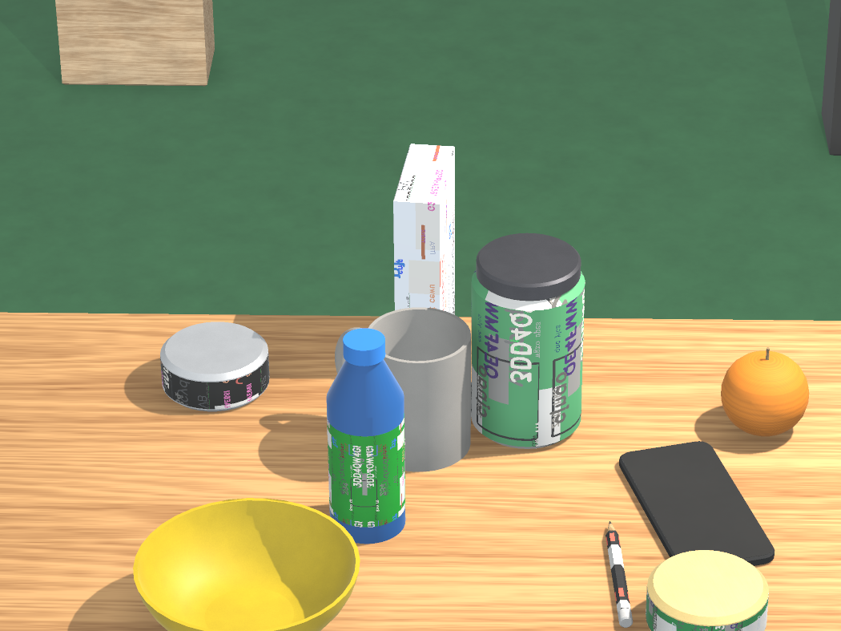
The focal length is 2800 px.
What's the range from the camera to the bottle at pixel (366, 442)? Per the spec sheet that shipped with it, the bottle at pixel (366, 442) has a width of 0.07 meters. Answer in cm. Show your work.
True span = 7.0 cm (given)
Endpoints: (328, 436), (404, 435)
Apparent span = √((404 - 328)² + (436 - 435)²) = 76 px
Distance = focal length · true span / apparent span = 2800 · 7.0 / 76 = 257.9 cm
